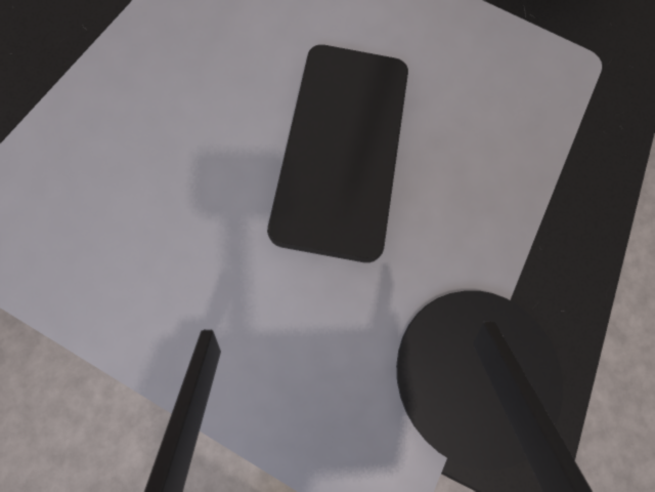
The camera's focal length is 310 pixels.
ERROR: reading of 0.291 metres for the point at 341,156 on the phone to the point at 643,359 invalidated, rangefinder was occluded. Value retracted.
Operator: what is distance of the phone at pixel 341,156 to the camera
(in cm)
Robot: 20.8
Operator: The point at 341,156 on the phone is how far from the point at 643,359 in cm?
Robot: 155.3
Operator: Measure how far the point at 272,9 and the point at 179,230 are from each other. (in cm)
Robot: 19
